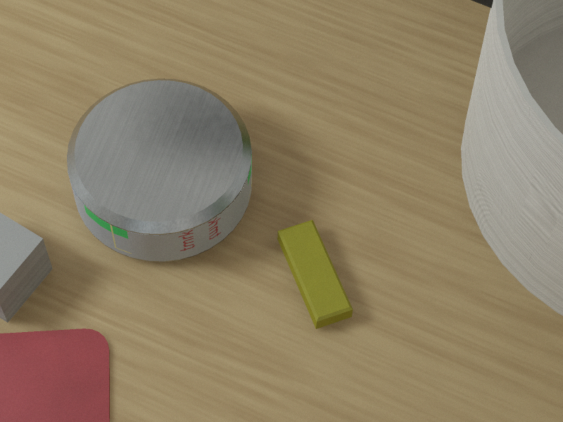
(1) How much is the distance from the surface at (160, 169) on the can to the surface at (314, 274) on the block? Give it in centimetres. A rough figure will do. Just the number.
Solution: 8
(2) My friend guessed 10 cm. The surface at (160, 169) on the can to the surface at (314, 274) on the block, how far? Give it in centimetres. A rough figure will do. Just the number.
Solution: 8
